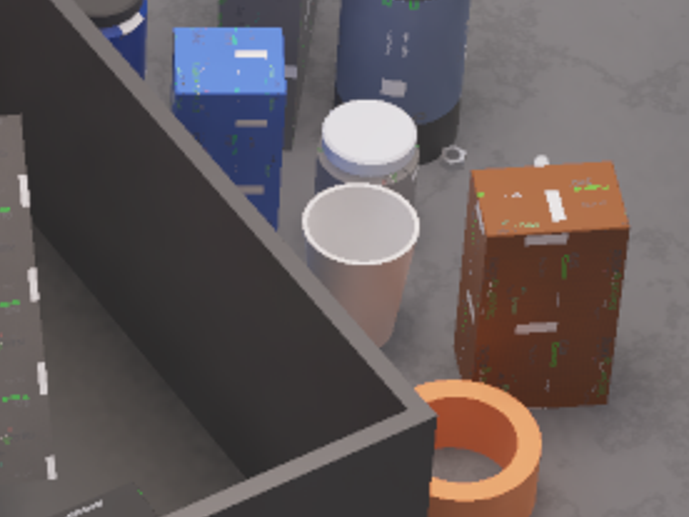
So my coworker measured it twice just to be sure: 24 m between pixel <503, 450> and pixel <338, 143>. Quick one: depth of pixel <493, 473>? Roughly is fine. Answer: 328 cm
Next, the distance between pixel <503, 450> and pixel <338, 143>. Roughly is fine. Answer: I think there's been a mix-up: it looks like 24 cm, not 24 m.
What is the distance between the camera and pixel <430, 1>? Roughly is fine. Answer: 338 cm
